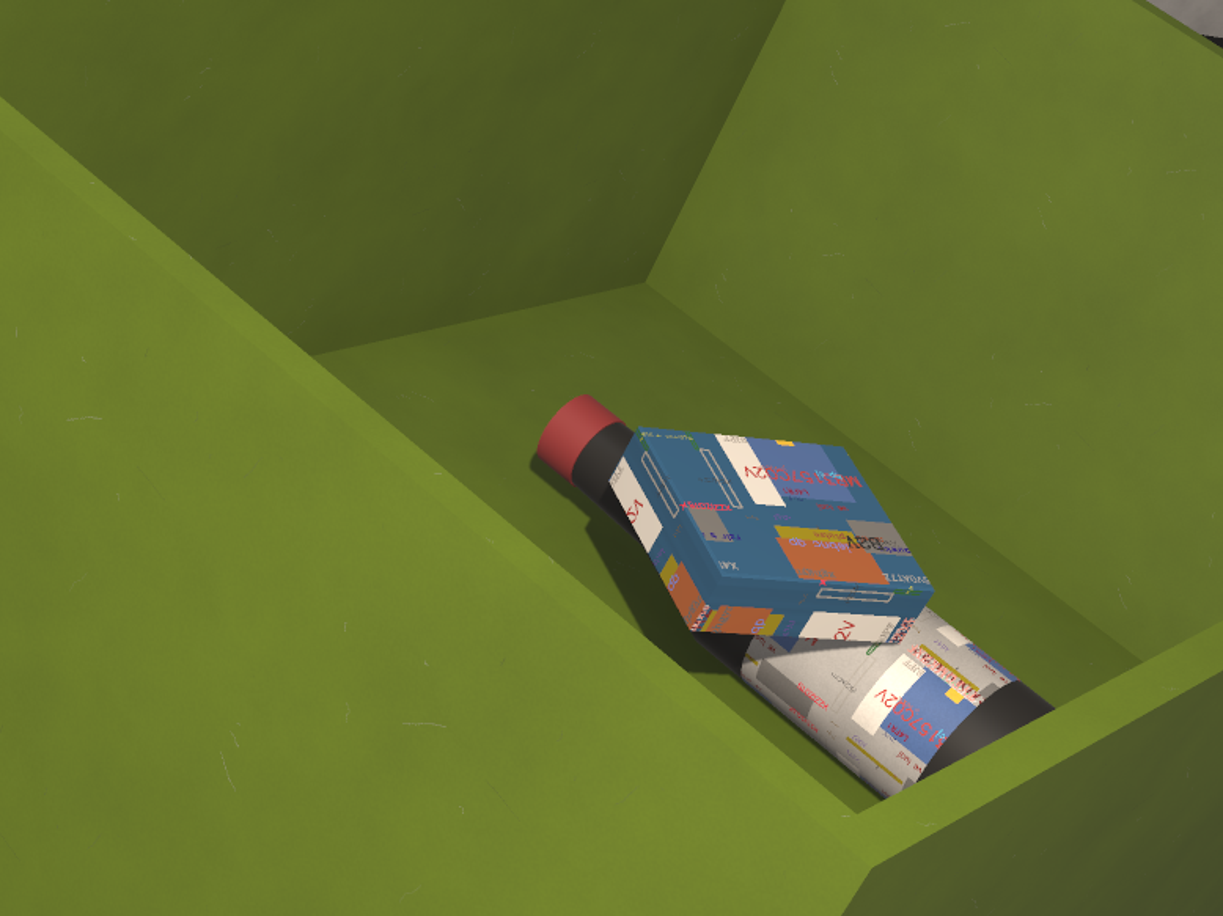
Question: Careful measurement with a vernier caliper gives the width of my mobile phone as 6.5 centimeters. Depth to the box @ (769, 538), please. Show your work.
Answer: Actual span ≈ 9.3 cm
Endpoints: (634, 525), (910, 552)
Apparent span = √((910 − 634)² + (552 − 525)²) = 277 px
Focal length ≈ 2700 px
Depth = focal length × actual span ÷ apparent span = 2700 × 9.3 ÷ 277 = 90.6 cm
